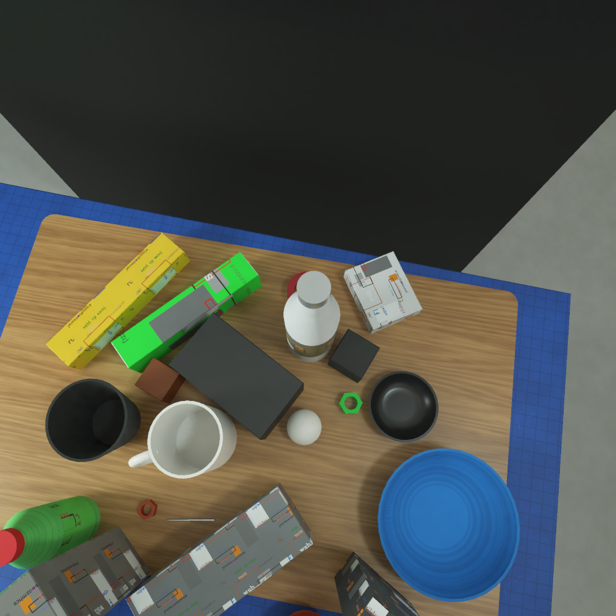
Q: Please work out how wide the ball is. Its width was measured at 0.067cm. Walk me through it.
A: 0.067cm can't be right, so I'll go by the picture.
Depth ≈ 57.3 cm
Opposite edges: (287, 426), (321, 426)
Size in the image = 321 - 287 = 34 px
Focal length ≈ 480 px
True size = depth * size in the image / focal length = 57.3 * 34 / 480 = 4.1 cm
